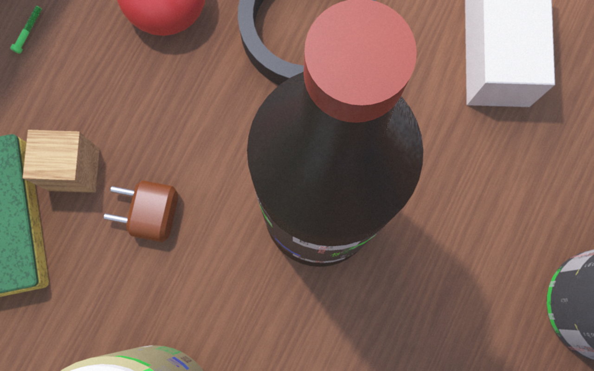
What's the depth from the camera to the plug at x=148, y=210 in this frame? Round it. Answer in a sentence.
Relative to the camera, the plug at x=148, y=210 sits at a depth of 0.46 m.

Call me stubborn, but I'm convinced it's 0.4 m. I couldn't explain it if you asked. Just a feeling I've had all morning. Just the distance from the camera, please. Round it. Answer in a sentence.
Relative to the camera, the plug at x=148, y=210 sits at a depth of 0.46 m.

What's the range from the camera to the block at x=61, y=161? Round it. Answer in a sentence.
The block at x=61, y=161 sits 0.44 m from the camera.

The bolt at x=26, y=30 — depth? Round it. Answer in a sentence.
The distance from the camera to the bolt at x=26, y=30 is 0.5 m.

